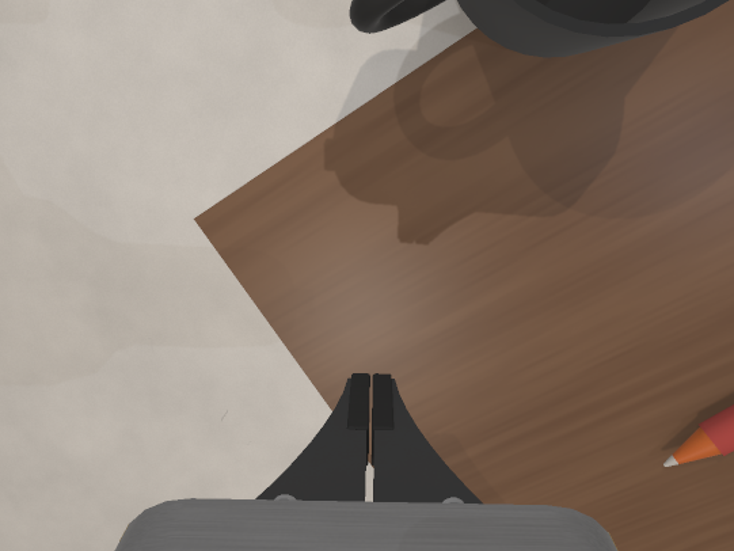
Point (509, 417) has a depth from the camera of 264 millimetres.
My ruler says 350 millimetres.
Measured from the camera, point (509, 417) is 350 millimetres away.
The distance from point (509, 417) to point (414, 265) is 121 millimetres.
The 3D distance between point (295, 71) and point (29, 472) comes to 361 millimetres.
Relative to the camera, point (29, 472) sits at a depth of 412 millimetres.
